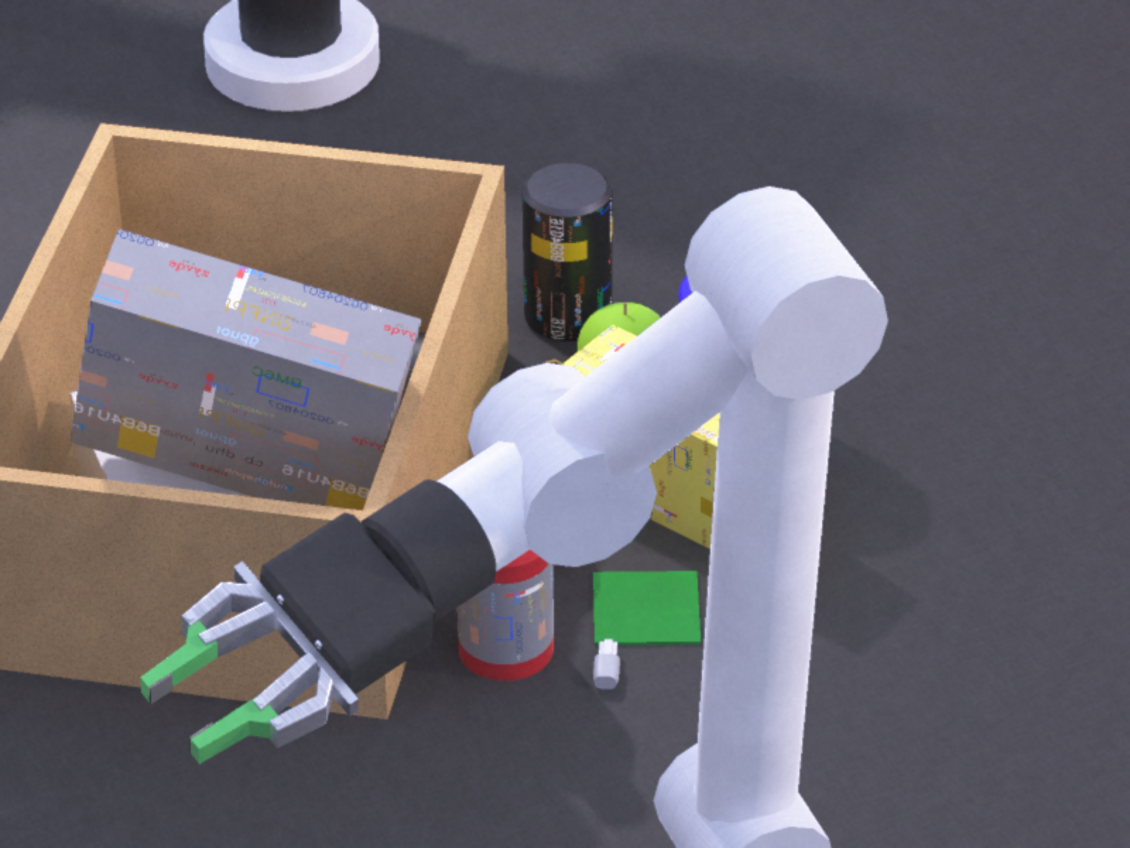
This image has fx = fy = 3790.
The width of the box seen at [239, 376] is 0.21 meters.
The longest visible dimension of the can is 0.13 meters.
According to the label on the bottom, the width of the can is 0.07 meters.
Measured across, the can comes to 0.07 meters.
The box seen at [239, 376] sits 2.67 meters from the camera.
